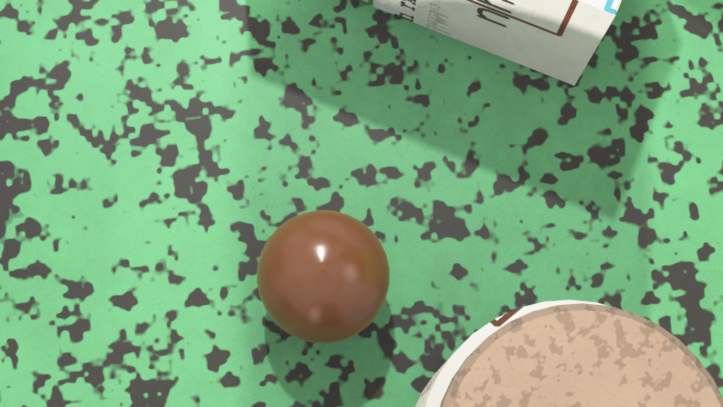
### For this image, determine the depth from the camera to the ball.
372 millimeters

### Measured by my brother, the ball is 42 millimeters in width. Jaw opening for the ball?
42 millimeters

